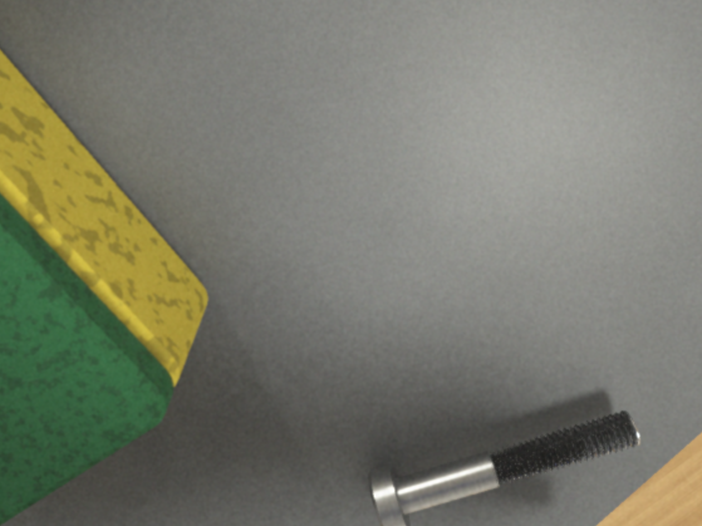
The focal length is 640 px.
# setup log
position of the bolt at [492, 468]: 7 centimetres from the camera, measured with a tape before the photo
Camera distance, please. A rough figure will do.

7 centimetres

